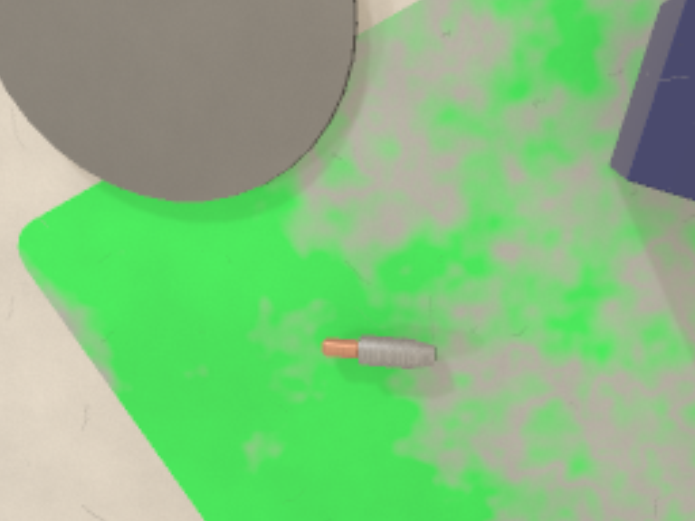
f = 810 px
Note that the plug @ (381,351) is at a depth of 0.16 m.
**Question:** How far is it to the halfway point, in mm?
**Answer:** 80mm

